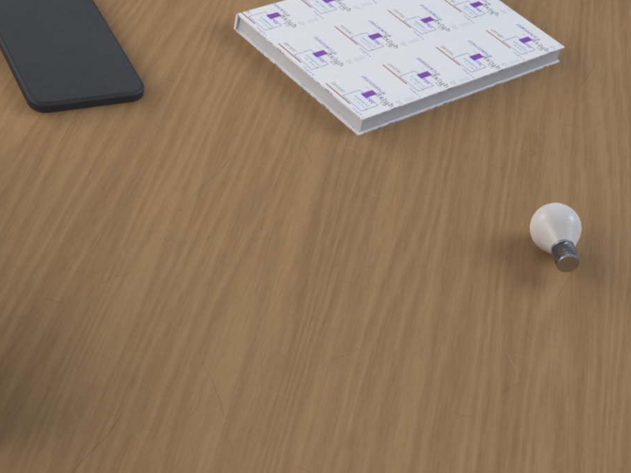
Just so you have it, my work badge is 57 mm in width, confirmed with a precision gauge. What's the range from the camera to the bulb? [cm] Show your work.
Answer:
Physical span ≈ 2.7 cm
Edge pixels: (532, 237), (579, 237)
Apparent span = 579 - 532 = 47 px
Focal length ≈ 1400 px
Distance = focal length · physical span / apparent span = 1400 · 2.7 / 47 = 80.4 cm
